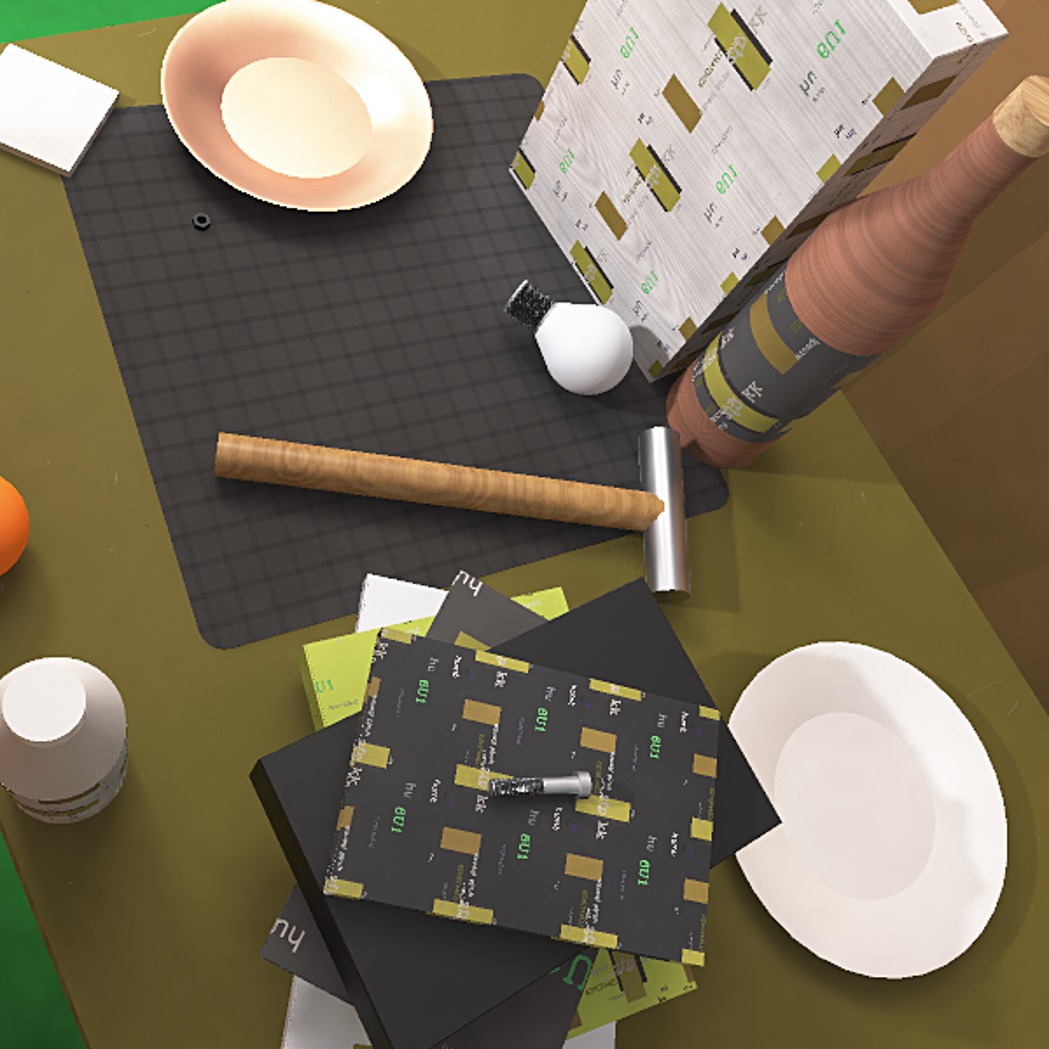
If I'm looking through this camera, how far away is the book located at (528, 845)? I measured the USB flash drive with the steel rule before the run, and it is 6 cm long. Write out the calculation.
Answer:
Physical size ≈ 17.2 cm
Edges: (351, 760), (711, 832)
Apparent size = √((711 - 351)² + (832 - 760)²) = 367 px
Focal length ≈ 1060 px
Distance = focal length · physical size / apparent size = 1060 · 17.2 / 367 = 49.7 cm
